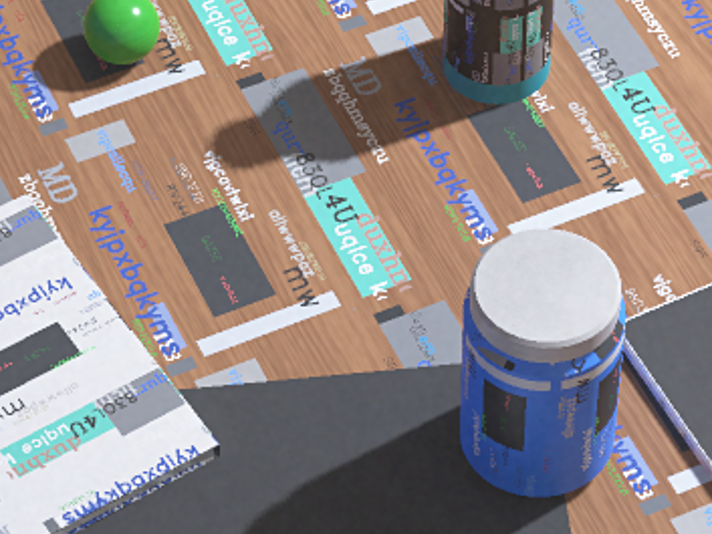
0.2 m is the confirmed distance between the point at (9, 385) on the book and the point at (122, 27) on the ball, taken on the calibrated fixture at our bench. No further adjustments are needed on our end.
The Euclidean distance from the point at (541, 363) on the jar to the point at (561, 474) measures 0.08 m.
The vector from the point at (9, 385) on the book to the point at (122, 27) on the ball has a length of 0.2 m.
